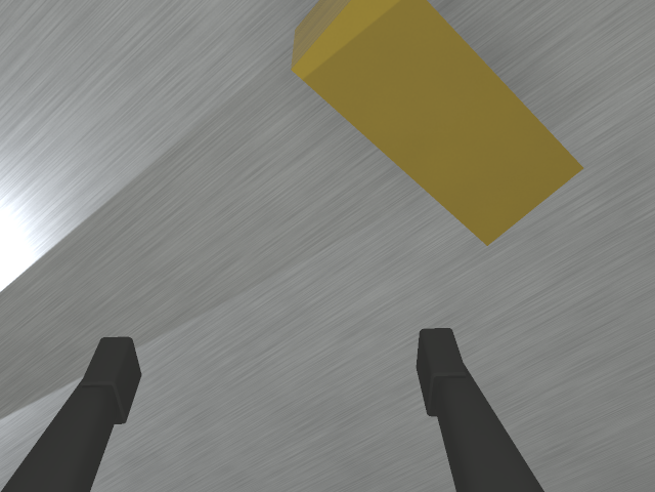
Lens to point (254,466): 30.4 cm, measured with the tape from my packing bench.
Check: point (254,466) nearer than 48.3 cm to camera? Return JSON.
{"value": true}

